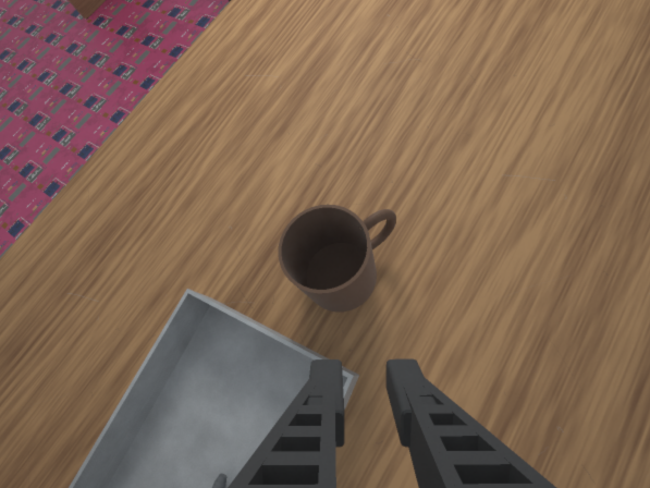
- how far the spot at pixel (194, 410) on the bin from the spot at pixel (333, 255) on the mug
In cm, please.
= 21.9
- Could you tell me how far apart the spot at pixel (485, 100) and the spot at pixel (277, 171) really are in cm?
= 27.8
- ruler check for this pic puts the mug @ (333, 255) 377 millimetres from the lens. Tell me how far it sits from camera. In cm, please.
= 37.7
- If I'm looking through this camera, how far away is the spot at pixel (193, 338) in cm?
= 37.6
